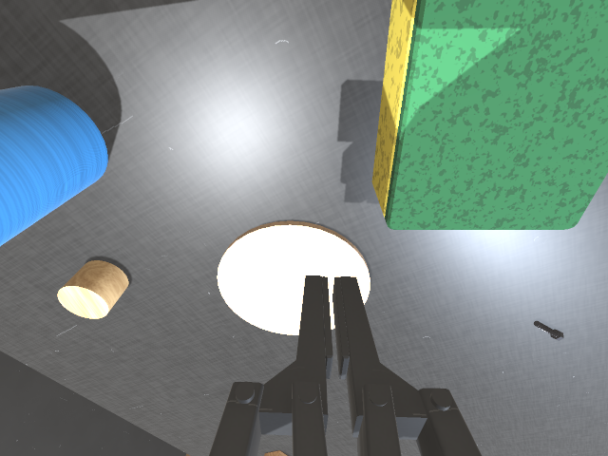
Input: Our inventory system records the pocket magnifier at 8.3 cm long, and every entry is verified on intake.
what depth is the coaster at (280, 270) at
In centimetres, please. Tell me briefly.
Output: Roughly 17.8 cm.
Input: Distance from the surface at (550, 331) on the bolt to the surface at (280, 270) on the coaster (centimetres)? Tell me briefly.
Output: The distance is about 18.9 cm.
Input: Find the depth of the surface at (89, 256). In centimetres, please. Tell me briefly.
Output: About 18.3 cm from the camera.
